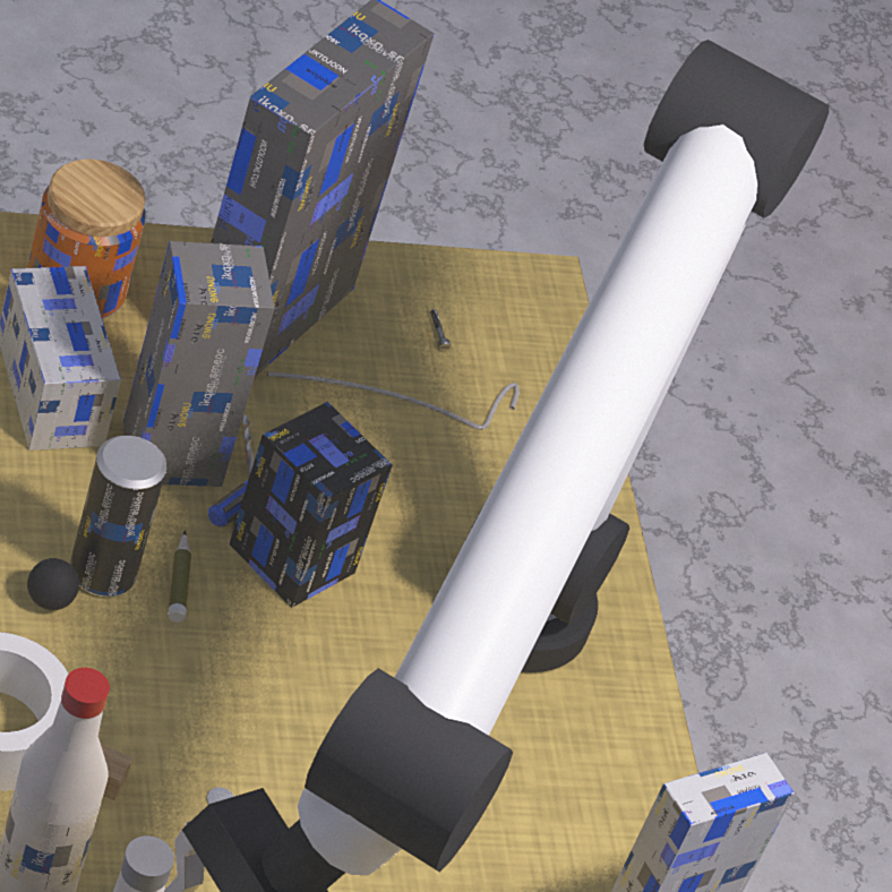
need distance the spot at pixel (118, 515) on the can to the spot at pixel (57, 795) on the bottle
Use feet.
1 ft
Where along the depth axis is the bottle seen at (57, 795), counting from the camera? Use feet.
7.5 ft
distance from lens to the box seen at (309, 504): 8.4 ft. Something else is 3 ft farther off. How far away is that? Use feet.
11.4 ft
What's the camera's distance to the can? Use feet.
8.3 ft
